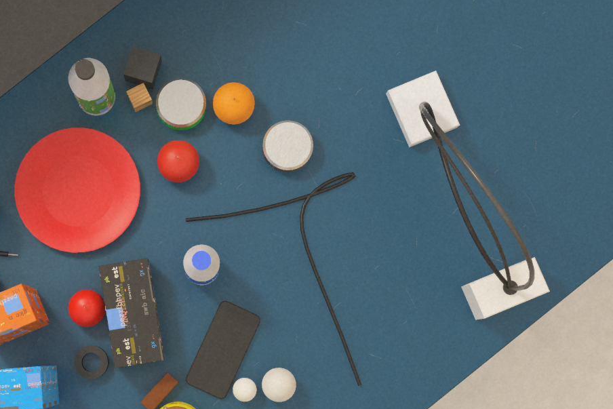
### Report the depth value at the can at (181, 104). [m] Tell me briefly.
The depth is 2.06 metres.

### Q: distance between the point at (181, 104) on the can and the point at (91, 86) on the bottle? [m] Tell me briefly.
About 0.19 metres, straight-line.

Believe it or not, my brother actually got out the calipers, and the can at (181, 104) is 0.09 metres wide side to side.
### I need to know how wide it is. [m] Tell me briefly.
From what you told me, 0.09 metres.

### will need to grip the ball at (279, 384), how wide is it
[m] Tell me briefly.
0.06 metres

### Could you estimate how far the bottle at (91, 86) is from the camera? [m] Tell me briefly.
The depth is 2.07 metres.

